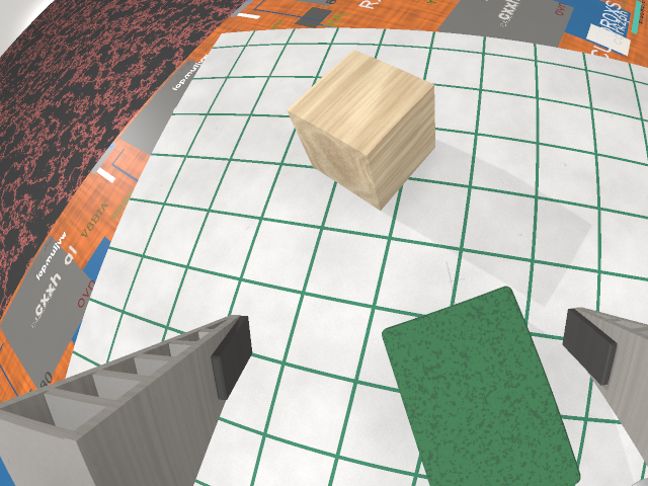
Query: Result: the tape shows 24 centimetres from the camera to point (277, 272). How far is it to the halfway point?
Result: That would be 12 centimetres.
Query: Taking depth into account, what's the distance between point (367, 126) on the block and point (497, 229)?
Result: It comes to 9.4 centimetres.
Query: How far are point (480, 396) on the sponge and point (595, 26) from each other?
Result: Straight line: 32.1 centimetres.
